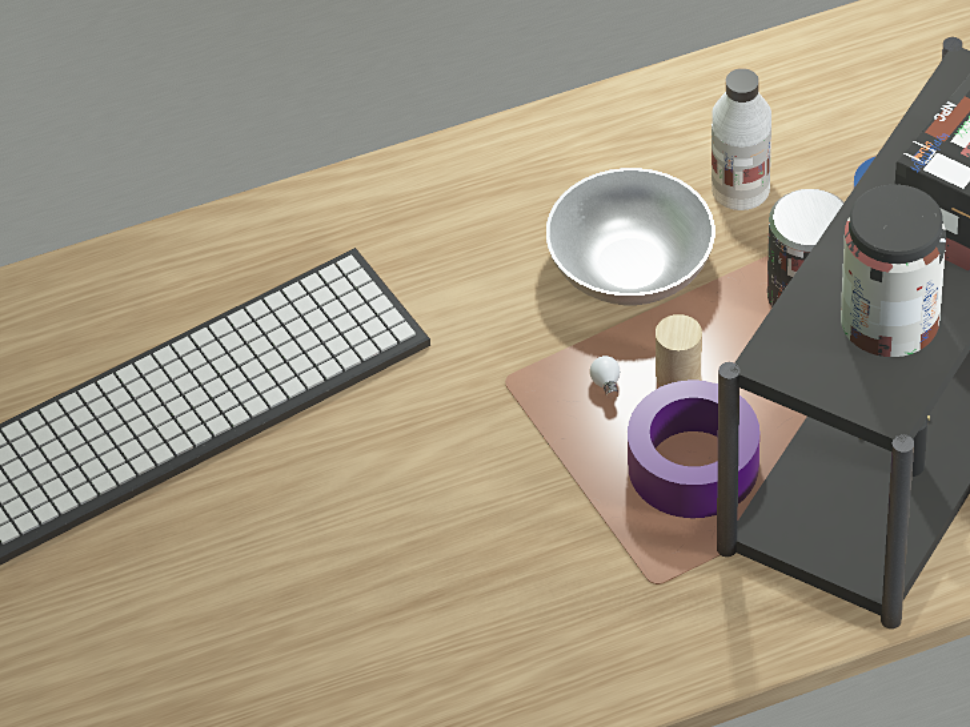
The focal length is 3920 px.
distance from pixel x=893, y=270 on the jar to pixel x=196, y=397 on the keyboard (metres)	0.7
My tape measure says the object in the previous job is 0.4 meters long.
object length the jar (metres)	0.14
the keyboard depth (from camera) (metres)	3.46
